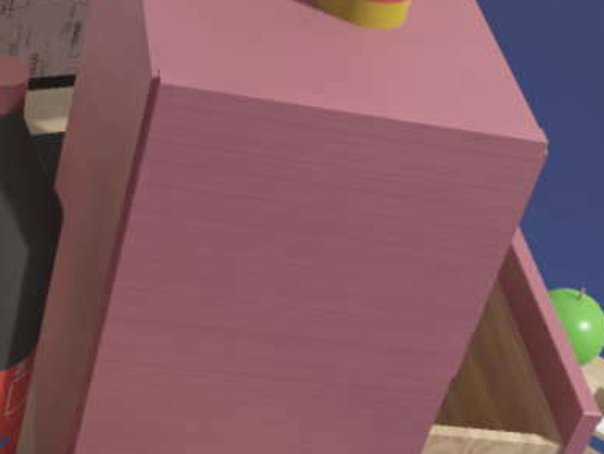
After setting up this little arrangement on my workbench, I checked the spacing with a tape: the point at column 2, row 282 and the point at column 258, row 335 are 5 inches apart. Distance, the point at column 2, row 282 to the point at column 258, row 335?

5 inches.

